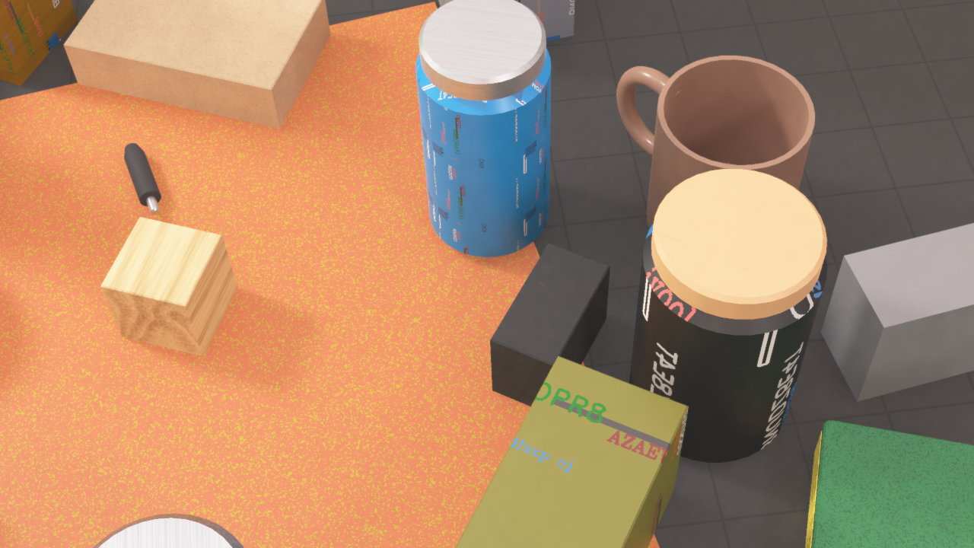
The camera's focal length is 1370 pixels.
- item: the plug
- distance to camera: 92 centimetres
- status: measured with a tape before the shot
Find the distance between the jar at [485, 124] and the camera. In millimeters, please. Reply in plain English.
781 mm.
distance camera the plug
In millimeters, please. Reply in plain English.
The stated value is 920 mm.
